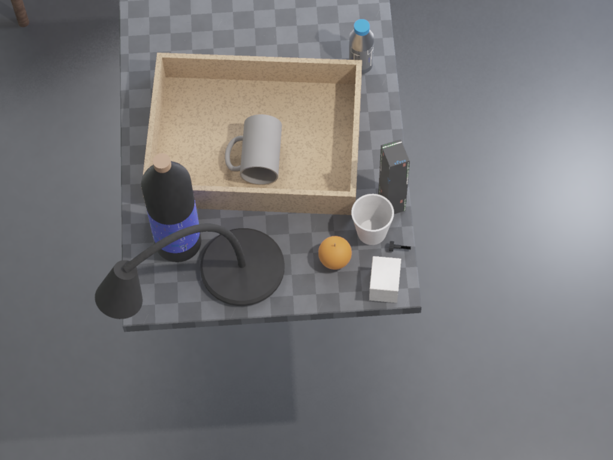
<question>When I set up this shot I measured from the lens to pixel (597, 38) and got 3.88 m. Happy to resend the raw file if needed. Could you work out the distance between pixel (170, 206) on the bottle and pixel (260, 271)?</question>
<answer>0.25 m</answer>
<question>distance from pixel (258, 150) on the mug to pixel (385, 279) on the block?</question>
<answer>It comes to 0.35 m.</answer>
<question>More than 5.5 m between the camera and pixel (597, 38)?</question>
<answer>no</answer>
